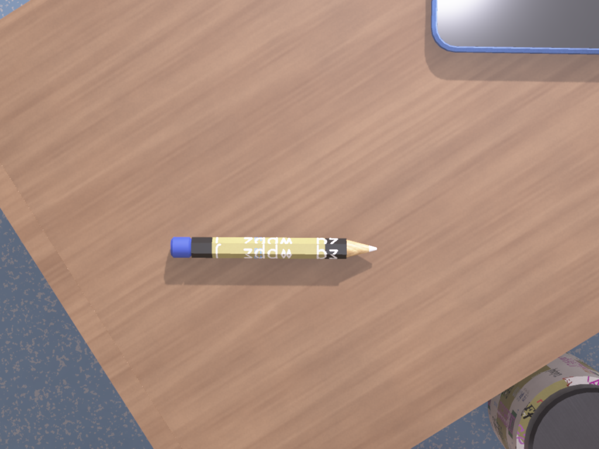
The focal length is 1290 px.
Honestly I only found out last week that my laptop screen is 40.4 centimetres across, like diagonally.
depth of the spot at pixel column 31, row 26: 54.9 centimetres
